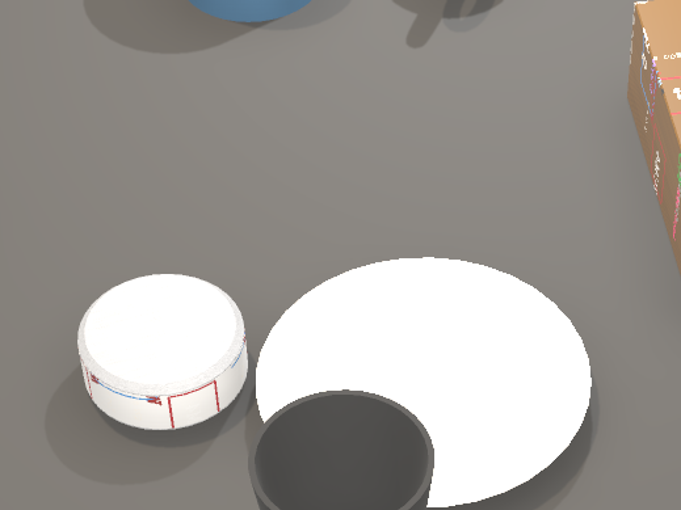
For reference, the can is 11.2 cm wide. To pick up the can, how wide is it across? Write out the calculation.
Real span ≈ 11.2 cm (your figure)
No estimate is needed, so the answer is 11.2 cm.
